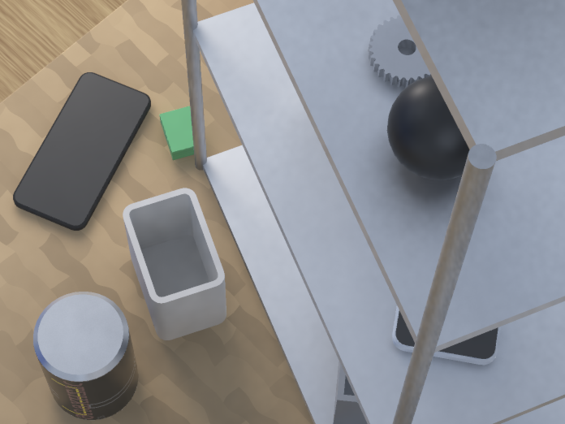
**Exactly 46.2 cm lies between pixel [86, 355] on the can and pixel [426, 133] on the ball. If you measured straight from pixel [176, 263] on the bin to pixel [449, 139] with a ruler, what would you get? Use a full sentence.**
From pixel [176, 263] on the bin to pixel [449, 139] it is 55.9 cm.

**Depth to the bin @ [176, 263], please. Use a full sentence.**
In camera coordinates, the bin @ [176, 263] has a depth of 131.5 cm.

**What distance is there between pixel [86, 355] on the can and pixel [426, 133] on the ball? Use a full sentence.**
Between pixel [86, 355] on the can and pixel [426, 133] on the ball, the distance is 46.2 cm.

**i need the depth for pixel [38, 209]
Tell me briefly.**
Along the camera's viewing axis, pixel [38, 209] is 132.8 cm out.

